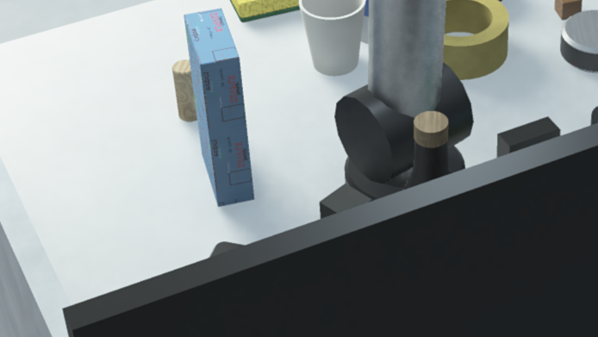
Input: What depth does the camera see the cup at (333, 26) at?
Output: Depth: 67.4 inches.
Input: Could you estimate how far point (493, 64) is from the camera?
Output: About 68.9 inches.
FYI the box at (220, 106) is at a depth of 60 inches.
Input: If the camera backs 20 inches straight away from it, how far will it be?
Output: That comes to 80 inches.
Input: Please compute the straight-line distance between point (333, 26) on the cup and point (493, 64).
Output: I get 7.6 inches.
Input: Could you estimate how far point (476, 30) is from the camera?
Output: The depth is 71.3 inches.
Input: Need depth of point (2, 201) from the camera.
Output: Depth: 44.9 inches.
